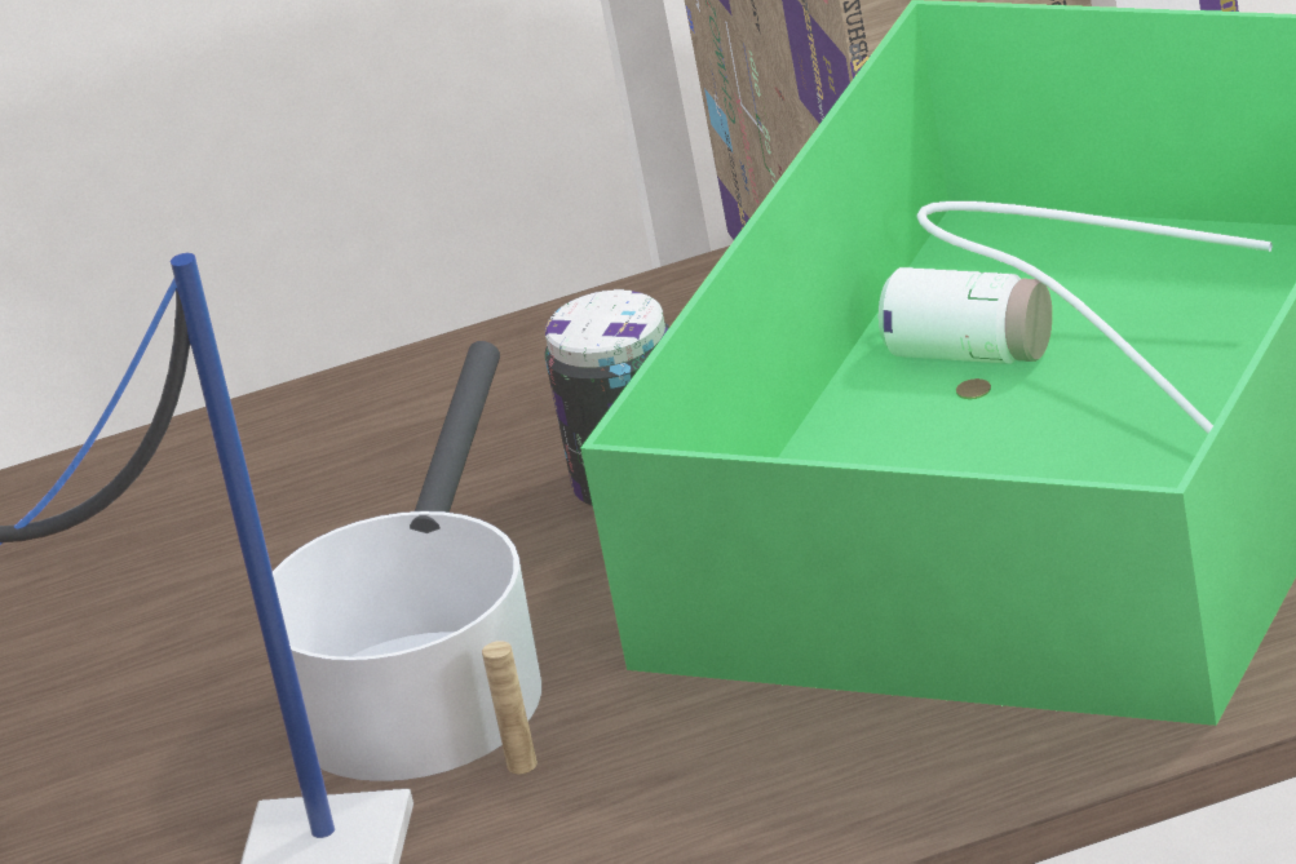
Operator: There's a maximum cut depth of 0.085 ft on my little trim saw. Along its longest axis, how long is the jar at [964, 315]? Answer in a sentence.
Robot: The overall length of the jar at [964, 315] works out to 0.4 ft.
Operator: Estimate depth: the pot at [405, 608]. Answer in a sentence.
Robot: The pot at [405, 608] sits 11.9 ft from the camera.
